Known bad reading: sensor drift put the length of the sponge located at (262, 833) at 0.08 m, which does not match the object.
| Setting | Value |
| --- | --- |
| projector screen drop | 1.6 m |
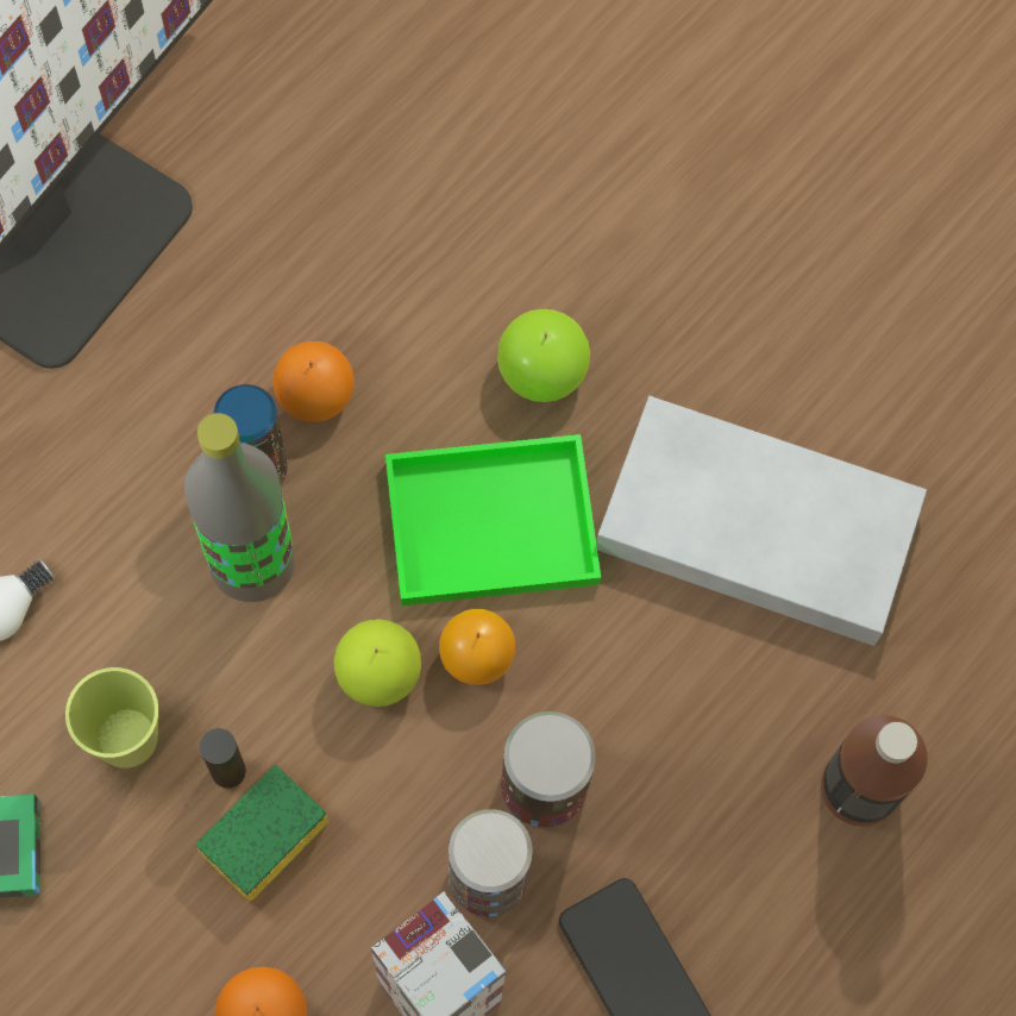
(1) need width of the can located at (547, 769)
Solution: 0.07 m
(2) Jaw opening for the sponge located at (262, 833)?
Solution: 0.07 m
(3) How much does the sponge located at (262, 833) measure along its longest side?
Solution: 0.09 m
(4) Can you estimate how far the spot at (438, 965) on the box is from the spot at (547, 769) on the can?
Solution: 0.2 m
